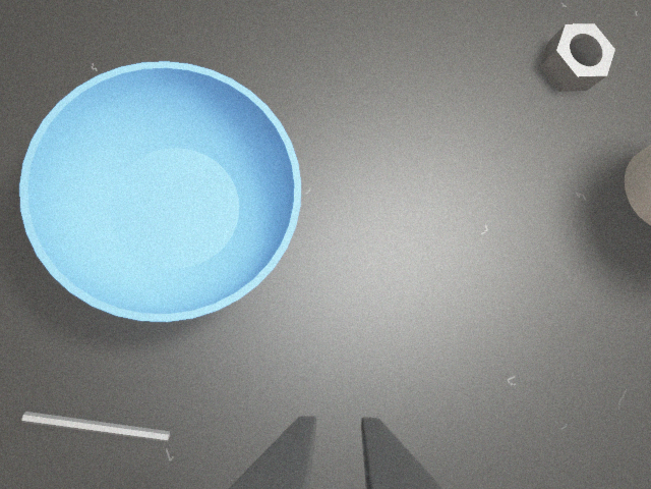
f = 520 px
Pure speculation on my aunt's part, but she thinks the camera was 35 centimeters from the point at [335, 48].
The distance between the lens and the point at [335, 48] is 28.2 centimeters.
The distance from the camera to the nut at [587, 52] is 30.1 centimeters.
